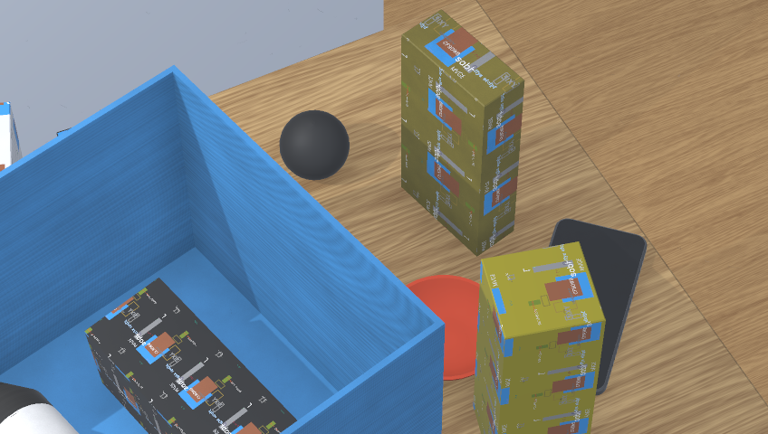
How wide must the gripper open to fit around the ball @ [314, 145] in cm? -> 6 cm
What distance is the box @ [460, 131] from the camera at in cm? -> 165 cm
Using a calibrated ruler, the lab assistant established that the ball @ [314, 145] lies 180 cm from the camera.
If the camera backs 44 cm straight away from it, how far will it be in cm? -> 224 cm
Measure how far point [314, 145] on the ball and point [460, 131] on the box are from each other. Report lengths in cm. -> 16 cm
